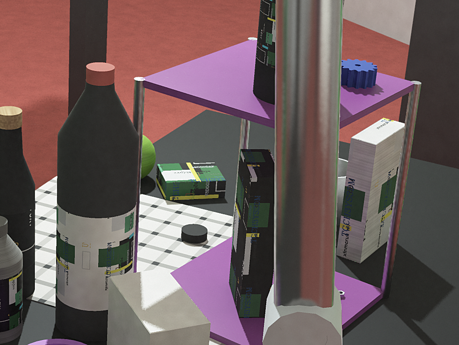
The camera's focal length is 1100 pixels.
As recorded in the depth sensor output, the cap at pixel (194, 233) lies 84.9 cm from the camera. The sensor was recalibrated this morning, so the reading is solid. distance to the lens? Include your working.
Depth = 84.9 cm, as given
So the depth is 84.9 cm.
